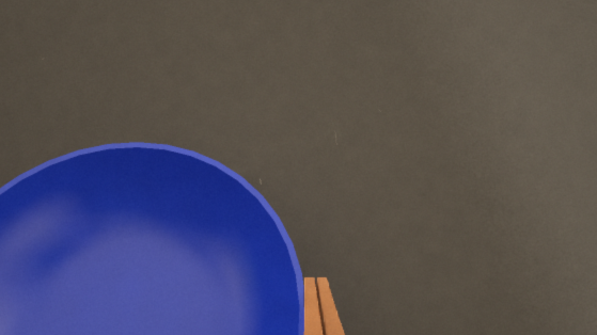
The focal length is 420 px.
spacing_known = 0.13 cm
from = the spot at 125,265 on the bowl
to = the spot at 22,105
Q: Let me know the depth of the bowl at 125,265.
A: 0.23 m
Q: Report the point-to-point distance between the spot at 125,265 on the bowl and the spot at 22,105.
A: I think there's been a mix-up: it looks like 0.13 m, not 0.13 cm.
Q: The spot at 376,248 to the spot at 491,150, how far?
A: 0.11 m
